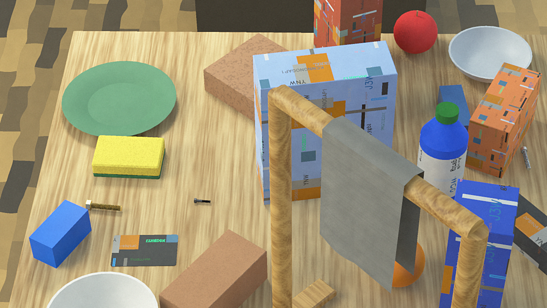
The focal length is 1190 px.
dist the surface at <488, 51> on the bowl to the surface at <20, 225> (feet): 4.4
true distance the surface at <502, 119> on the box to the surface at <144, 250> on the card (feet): 1.7
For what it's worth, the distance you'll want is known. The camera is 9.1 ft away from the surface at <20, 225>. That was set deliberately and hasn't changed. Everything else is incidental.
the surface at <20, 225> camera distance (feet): 9.1
